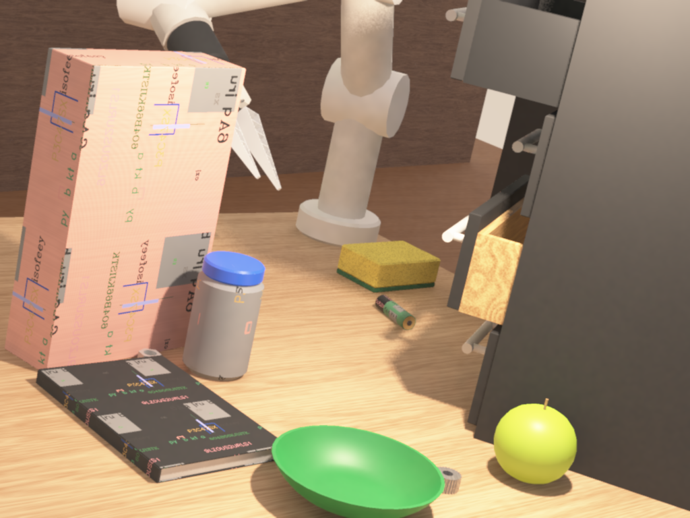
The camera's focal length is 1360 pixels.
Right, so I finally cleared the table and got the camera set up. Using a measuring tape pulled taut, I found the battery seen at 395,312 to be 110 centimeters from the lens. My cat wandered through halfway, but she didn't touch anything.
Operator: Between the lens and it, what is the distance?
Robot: 110 centimeters
